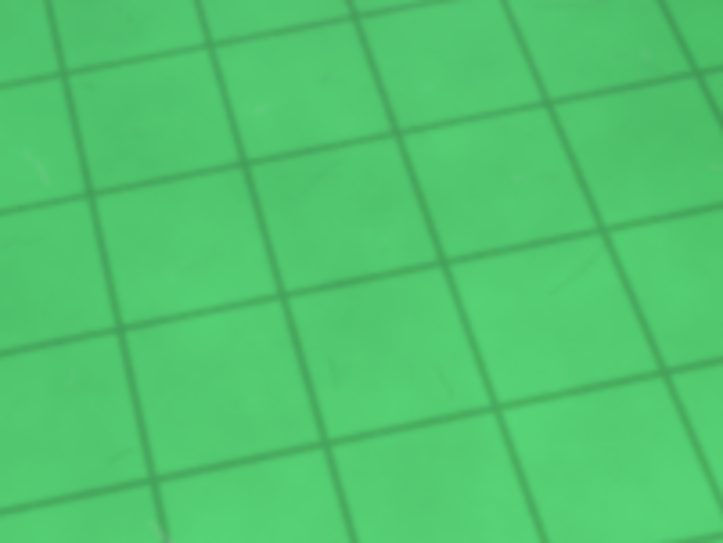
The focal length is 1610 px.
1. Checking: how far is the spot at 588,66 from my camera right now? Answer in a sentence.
The distance from the camera to the spot at 588,66 is 556 millimetres.
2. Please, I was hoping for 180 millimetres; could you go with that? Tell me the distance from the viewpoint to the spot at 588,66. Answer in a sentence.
The spot at 588,66 is at a depth of 556 millimetres.
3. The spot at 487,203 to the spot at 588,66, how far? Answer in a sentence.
The distance from the spot at 487,203 to the spot at 588,66 is 67 millimetres.
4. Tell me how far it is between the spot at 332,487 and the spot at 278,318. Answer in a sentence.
Taking depth into account, the spot at 332,487 and the spot at 278,318 are 58 millimetres apart.
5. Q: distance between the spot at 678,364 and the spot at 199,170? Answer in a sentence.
The vector from the spot at 678,364 to the spot at 199,170 has a length of 161 millimetres.
